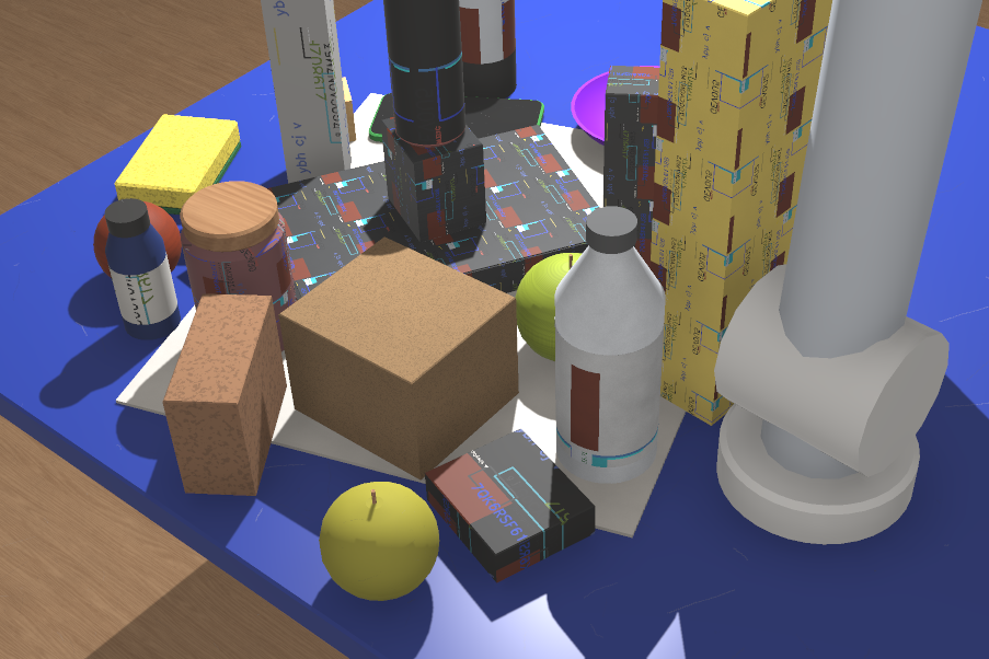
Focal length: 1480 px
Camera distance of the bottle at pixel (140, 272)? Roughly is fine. The distance between the lens and the bottle at pixel (140, 272) is 106 cm.
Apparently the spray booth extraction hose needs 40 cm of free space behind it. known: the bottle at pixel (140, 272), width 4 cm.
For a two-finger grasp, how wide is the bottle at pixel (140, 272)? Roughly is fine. Measured across, the bottle at pixel (140, 272) comes to 4 cm.
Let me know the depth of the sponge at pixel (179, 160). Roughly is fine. The distance from the camera to the sponge at pixel (179, 160) is 120 cm.
